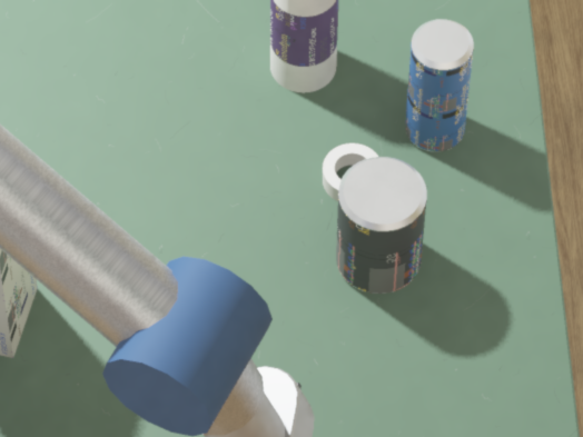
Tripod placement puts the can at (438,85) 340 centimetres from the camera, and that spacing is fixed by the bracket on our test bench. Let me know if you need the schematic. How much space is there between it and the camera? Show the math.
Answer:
Distance ≈ 340.0 cm (your figure)
No estimate is needed, so the answer is 340.0 cm.
